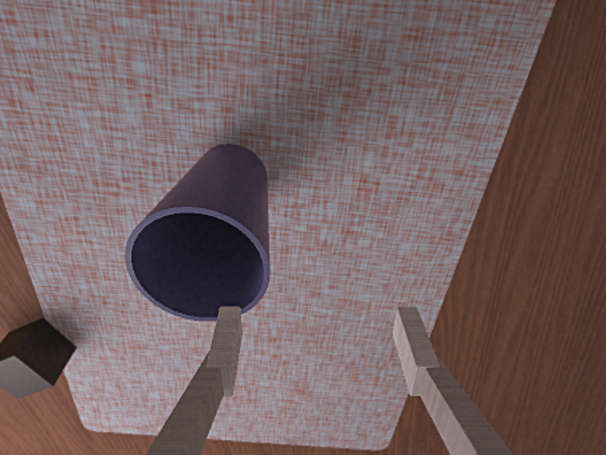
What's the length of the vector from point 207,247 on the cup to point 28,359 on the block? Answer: Estimated: 0.212 m.
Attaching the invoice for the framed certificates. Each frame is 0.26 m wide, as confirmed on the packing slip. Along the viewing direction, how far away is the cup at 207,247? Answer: Somewhere near 0.26 m.
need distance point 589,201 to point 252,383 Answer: About 0.335 m, straight-line.
